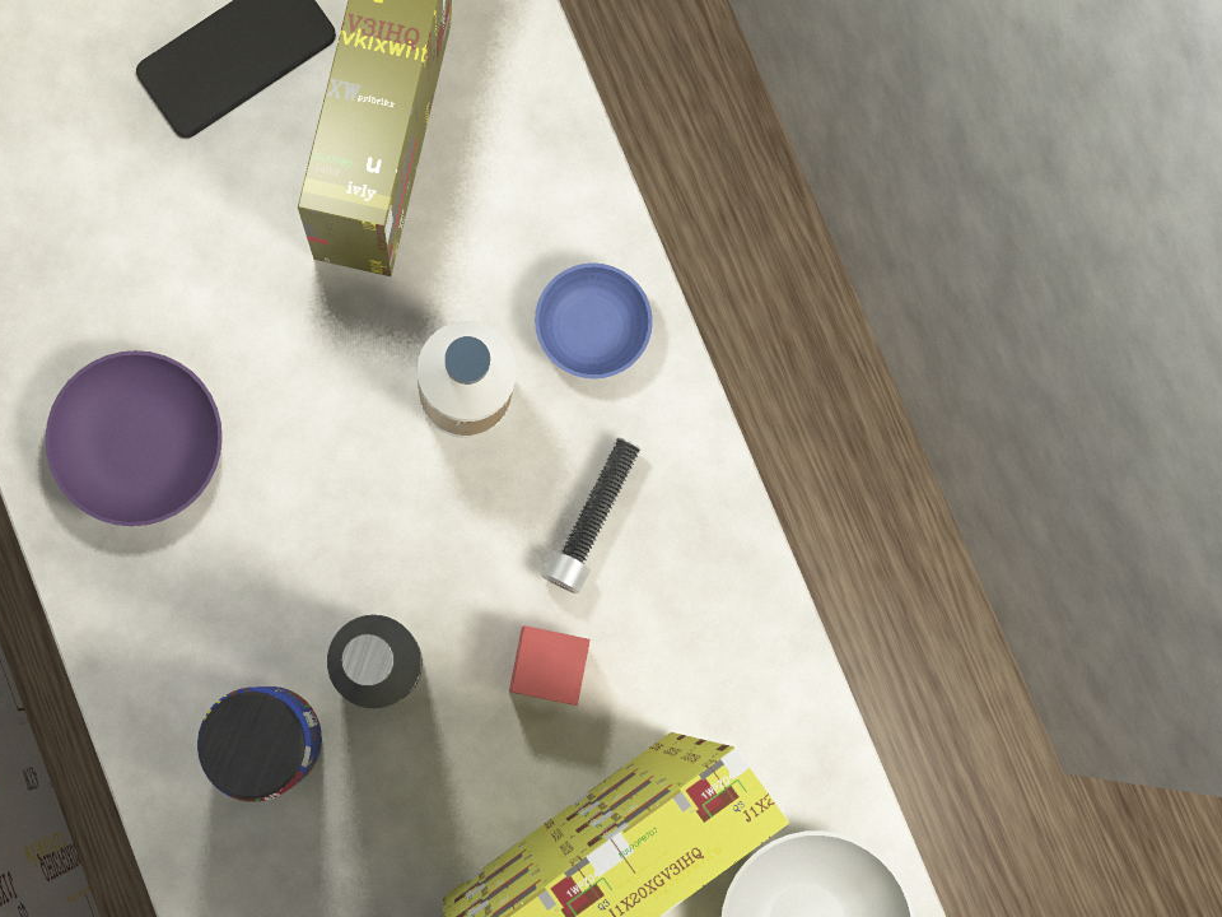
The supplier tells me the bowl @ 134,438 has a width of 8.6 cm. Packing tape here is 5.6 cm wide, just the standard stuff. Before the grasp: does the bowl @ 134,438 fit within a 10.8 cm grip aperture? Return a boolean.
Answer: true
